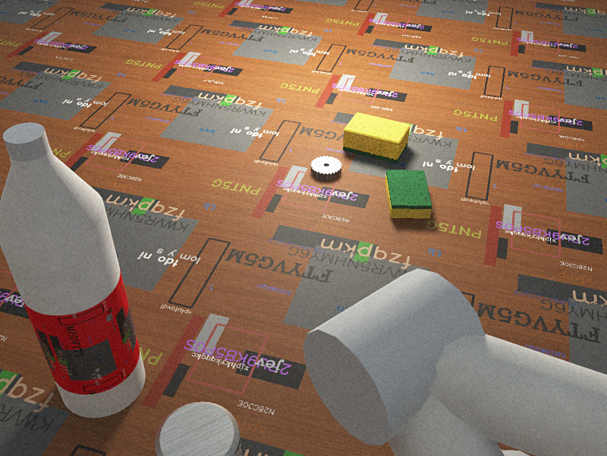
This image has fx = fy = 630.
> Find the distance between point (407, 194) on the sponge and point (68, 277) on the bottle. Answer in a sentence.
The 3D distance between point (407, 194) on the sponge and point (68, 277) on the bottle comes to 51.6 cm.
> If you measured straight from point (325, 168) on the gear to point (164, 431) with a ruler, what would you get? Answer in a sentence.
The vector from point (325, 168) on the gear to point (164, 431) has a length of 55 cm.
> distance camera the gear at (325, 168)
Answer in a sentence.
Measured from the camera, the gear at (325, 168) is 96.8 cm away.
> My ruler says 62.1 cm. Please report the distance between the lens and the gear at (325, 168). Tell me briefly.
The depth at the gear at (325, 168) is 62.1 cm.
